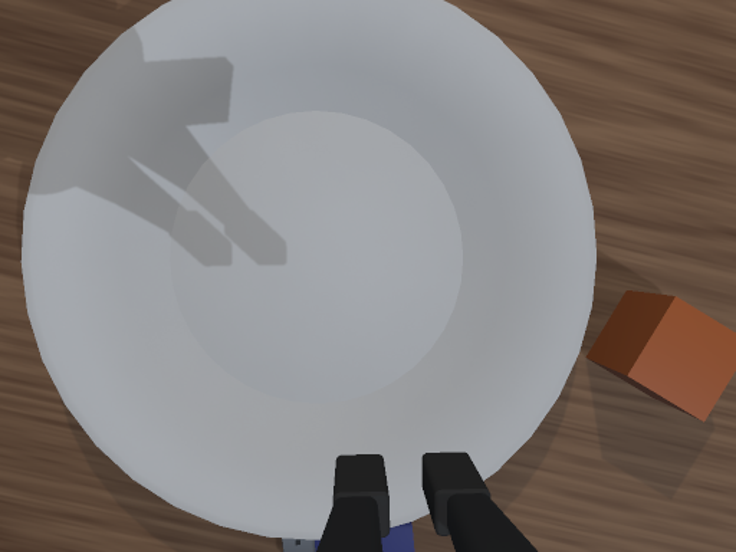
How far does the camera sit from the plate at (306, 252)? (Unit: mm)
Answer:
188
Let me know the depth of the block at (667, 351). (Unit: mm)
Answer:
167
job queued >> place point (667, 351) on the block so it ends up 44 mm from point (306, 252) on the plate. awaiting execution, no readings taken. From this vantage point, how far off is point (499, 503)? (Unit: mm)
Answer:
198
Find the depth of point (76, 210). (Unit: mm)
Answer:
172
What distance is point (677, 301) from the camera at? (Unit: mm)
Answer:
167
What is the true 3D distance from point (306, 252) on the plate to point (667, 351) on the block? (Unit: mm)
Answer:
125
